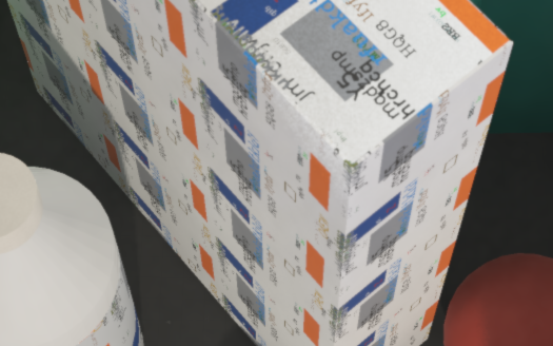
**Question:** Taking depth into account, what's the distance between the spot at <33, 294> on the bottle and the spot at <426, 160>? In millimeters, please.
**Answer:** ~151 mm.

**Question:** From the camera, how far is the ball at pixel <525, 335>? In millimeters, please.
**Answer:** ~554 mm.

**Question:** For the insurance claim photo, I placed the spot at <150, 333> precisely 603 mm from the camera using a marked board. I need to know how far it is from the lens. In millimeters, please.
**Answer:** 603 mm.

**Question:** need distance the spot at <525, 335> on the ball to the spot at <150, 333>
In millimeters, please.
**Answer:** ~161 mm.

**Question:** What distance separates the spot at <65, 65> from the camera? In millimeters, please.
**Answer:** ~562 mm.

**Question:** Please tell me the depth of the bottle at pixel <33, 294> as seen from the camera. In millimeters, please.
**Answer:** ~468 mm.

